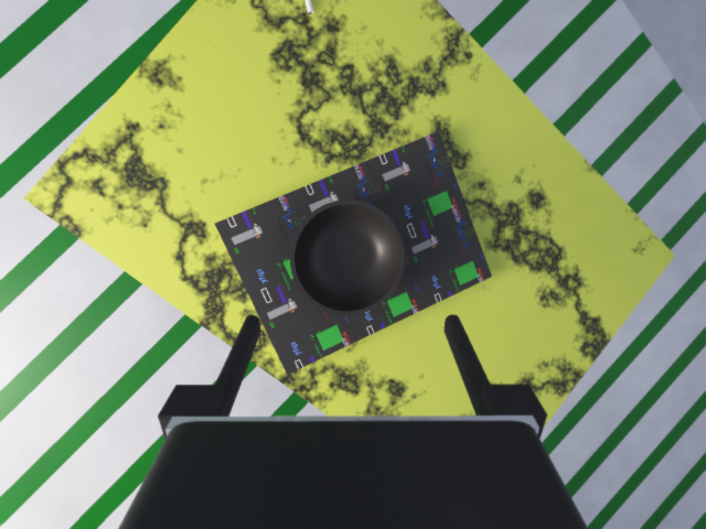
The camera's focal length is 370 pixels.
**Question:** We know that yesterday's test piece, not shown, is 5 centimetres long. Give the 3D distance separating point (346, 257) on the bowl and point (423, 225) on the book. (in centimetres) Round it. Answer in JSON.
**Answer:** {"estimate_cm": 6}

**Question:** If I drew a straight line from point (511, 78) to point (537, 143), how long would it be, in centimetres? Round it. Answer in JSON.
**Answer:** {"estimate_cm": 6}

